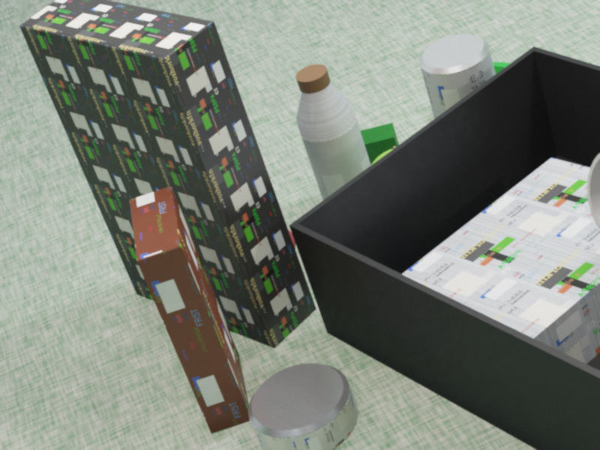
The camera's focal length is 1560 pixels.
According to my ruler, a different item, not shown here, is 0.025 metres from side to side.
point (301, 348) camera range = 1.36 metres.
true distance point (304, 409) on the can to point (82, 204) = 0.51 metres.
